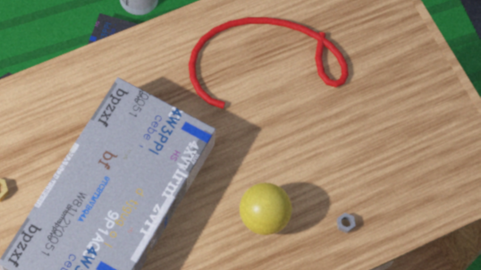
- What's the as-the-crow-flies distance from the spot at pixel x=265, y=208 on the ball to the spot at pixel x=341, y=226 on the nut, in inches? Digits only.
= 2.7
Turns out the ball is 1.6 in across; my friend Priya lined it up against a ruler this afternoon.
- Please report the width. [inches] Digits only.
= 1.6
